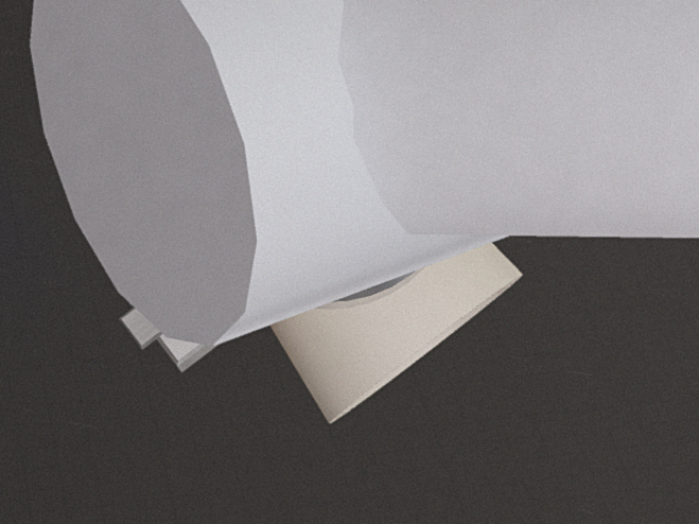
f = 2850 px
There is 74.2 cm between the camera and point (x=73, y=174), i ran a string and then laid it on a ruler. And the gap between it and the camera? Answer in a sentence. The camera sees point (x=73, y=174) at a depth of 74.2 cm.
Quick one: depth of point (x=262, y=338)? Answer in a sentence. Seen from the camera, point (x=262, y=338) lies at a depth of 341.9 cm.
